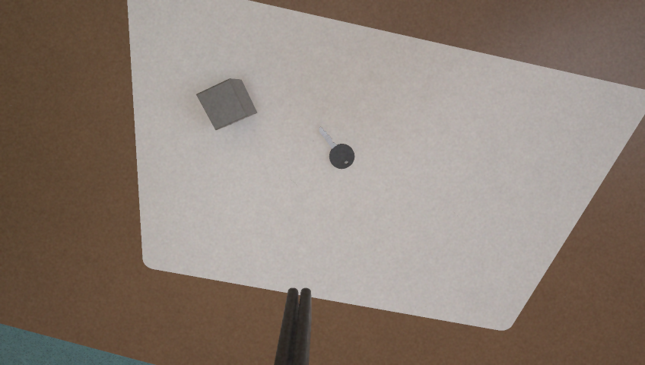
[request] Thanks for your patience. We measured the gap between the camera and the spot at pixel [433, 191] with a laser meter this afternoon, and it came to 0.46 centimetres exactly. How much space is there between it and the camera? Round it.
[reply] 0.46 centimetres can't be right. It looks like about 29 centimetres.
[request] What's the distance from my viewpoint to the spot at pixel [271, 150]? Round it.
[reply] ~28 centimetres
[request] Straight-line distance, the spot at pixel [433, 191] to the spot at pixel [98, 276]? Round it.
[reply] ~44 centimetres
